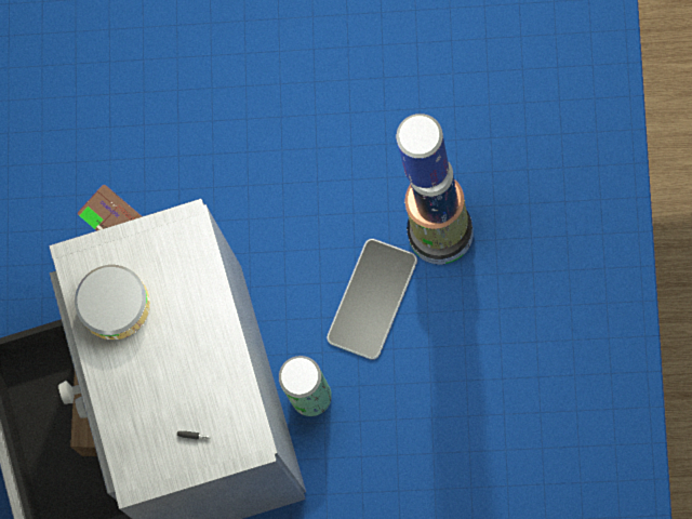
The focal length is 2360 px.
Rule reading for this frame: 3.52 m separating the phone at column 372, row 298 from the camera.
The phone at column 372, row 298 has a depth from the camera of 3.52 m.
